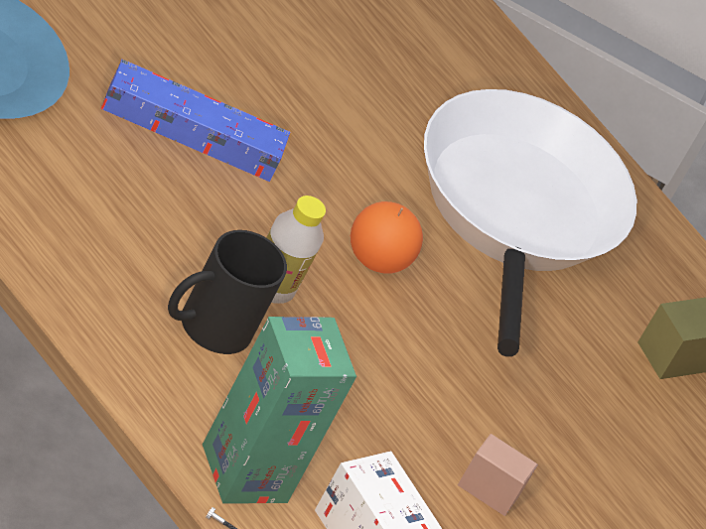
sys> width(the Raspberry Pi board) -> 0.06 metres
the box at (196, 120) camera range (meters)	4.93
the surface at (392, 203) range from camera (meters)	4.91
